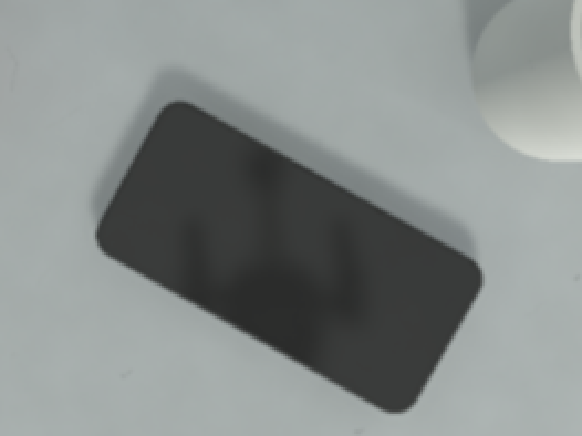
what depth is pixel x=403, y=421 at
13.8 inches.
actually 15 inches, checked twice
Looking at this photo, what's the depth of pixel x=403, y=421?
15 inches.
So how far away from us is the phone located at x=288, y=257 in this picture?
14.4 inches.
